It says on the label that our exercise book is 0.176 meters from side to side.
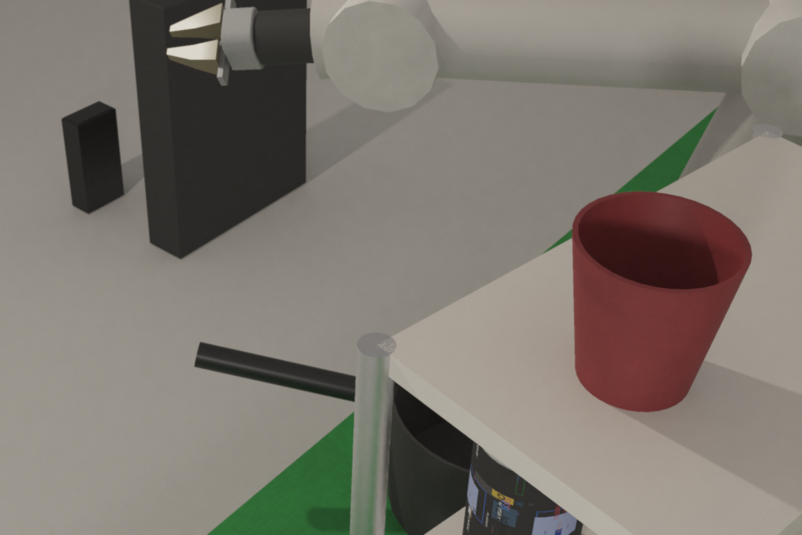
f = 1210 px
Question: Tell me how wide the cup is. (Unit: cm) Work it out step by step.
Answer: Distance: about 59.0 cm
Edge pixels: (572, 263), (716, 333)
Span in pixels = sqrt((716 - 572)^2 + (333 - 263)^2) = 160 px
Actual span = distance * span in pixels / focal length = 59.0 * 160 / 1210 = 7.8 cm
